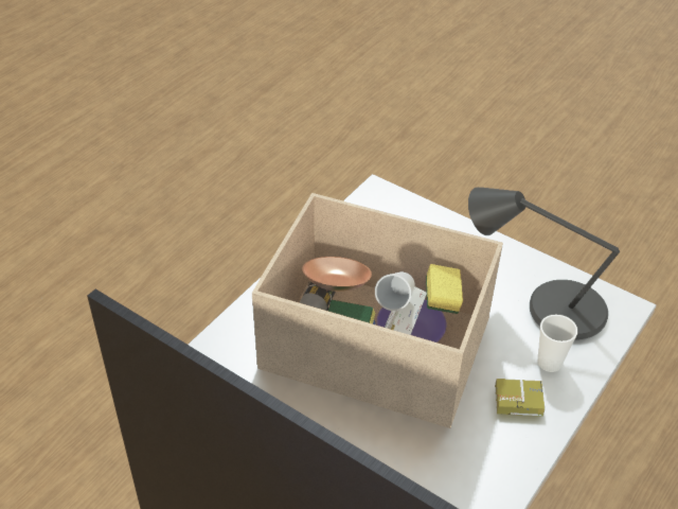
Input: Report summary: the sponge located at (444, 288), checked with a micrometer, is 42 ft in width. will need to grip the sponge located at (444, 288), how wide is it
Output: 42 ft can't be right. It looks like about 0.2 ft.
